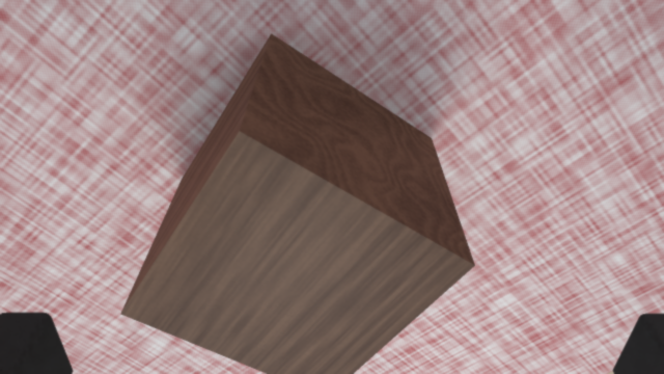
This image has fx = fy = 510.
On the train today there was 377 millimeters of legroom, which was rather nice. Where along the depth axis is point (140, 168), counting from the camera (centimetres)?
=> 15.3 cm
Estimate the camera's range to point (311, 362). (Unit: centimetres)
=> 11.9 cm
